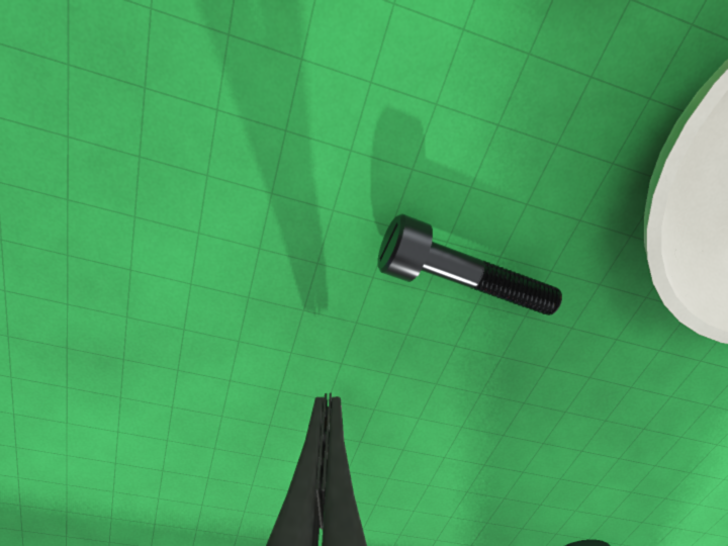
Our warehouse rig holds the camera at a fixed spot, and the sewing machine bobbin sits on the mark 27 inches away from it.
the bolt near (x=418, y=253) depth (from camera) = 4 inches
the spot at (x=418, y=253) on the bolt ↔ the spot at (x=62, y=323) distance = 4 inches
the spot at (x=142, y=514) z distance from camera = 6.5 inches
